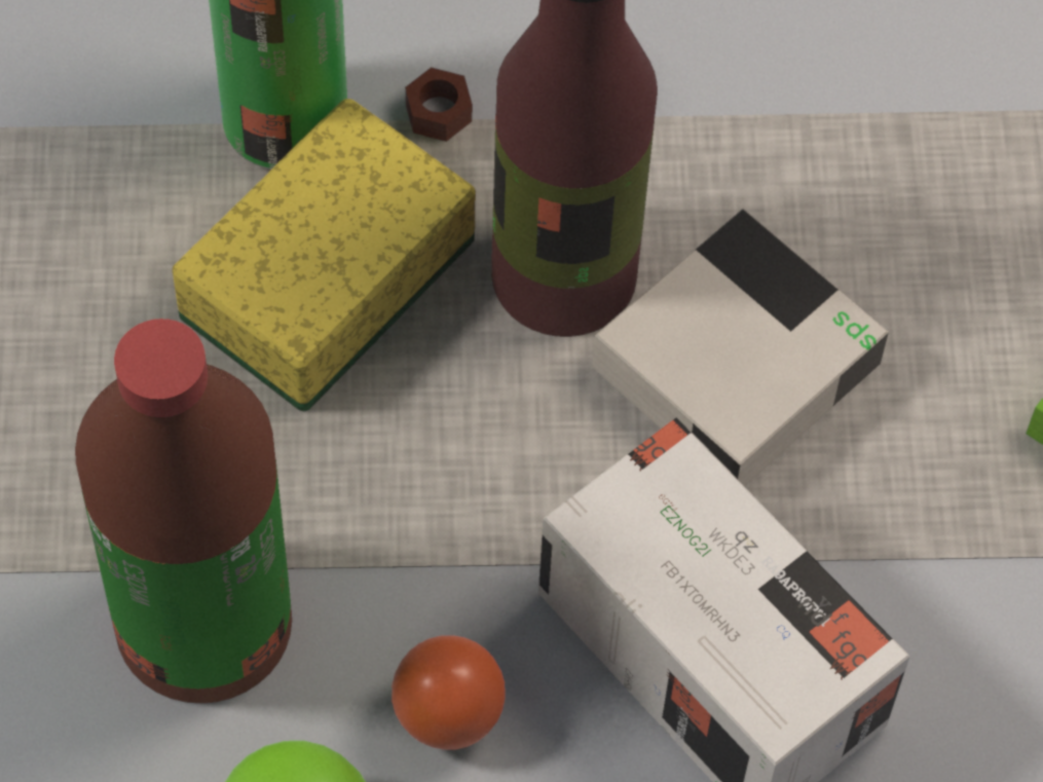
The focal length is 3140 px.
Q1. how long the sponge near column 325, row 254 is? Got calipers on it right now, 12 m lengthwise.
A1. 12 m can't be right. It looks like about 11.5 cm.

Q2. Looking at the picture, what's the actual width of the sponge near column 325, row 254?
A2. 7.9 cm

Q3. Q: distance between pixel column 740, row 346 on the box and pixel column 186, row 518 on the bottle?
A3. 27.7 cm

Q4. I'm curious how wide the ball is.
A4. 4.2 cm

